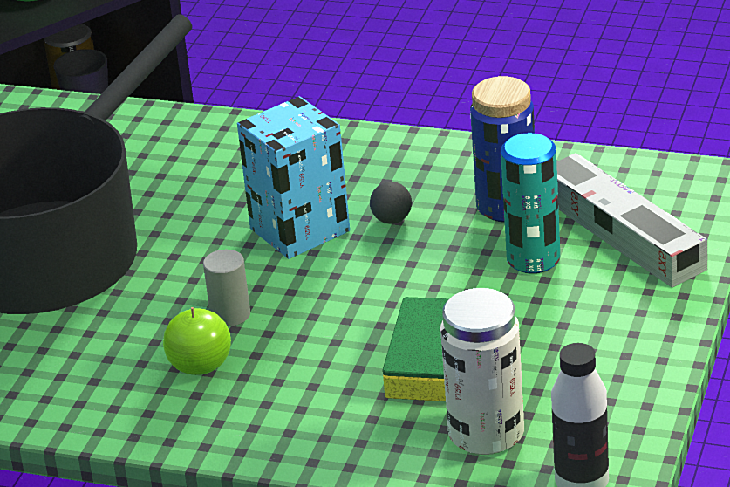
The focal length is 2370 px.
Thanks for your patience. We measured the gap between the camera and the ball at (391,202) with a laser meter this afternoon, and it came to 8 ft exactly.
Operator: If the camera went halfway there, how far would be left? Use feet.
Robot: It works out to 4 ft.
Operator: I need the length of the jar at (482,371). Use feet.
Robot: 0.5 ft.
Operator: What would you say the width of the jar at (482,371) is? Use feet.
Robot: 0.2 ft
